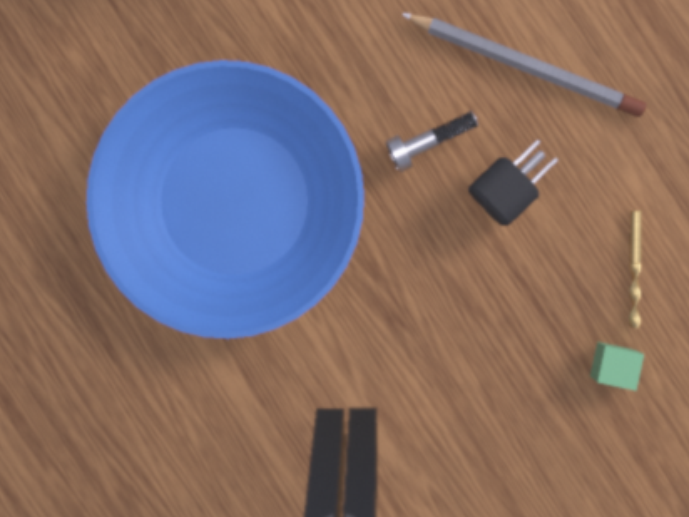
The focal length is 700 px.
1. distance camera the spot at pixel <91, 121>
39.1 cm
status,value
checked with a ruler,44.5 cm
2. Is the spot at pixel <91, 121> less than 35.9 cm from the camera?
no
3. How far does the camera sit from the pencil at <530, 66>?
41.4 cm
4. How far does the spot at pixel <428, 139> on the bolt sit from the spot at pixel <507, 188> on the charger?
5.6 cm
